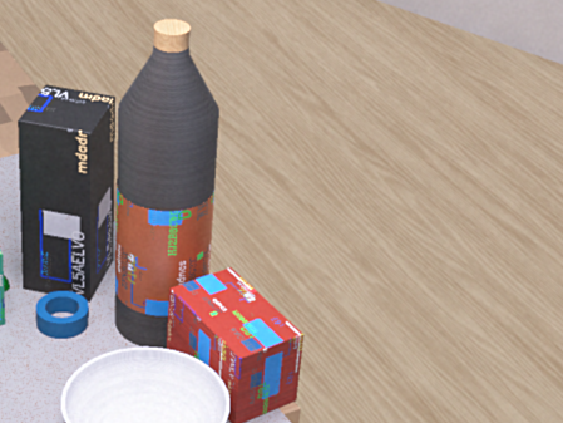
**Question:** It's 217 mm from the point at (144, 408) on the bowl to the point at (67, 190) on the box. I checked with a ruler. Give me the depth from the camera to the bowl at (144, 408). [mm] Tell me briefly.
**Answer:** 1195 mm from the camera.

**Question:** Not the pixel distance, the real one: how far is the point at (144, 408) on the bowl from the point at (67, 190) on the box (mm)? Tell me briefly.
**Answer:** Straight line: 217 mm.

